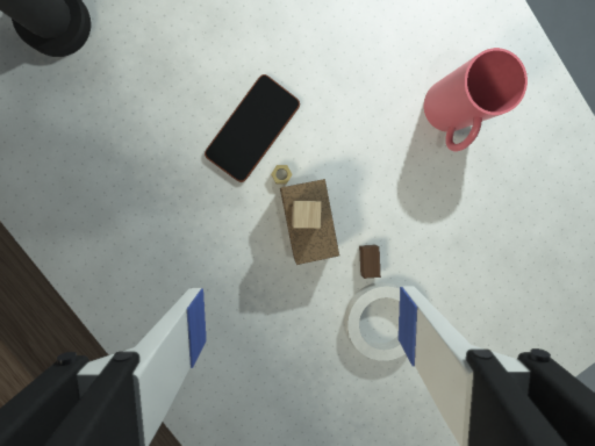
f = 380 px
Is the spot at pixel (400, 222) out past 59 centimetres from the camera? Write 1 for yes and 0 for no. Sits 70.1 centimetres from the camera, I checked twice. 1
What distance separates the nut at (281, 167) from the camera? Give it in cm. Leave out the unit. 66.1
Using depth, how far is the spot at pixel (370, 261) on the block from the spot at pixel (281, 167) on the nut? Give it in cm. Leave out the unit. 22.8
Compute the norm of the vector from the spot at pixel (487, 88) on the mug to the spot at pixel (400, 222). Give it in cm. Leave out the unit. 26.8
